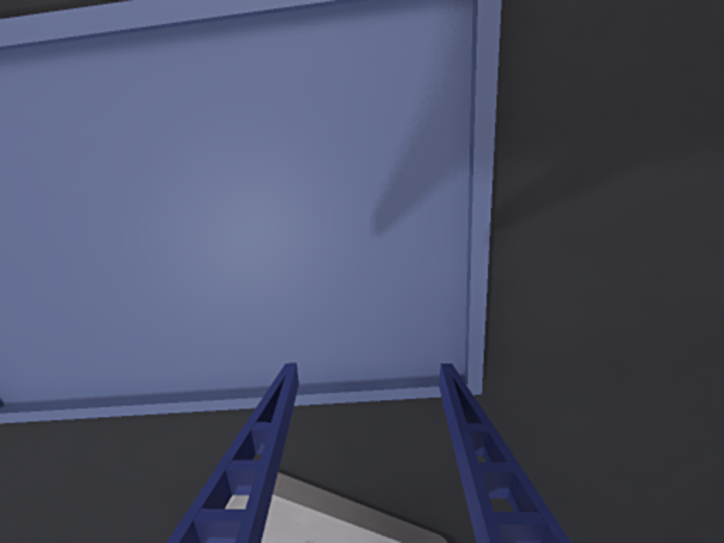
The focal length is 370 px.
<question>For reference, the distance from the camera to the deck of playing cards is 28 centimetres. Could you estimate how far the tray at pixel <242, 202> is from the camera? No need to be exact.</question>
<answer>17 centimetres</answer>
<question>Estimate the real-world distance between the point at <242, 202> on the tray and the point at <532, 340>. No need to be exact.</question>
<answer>16 centimetres</answer>
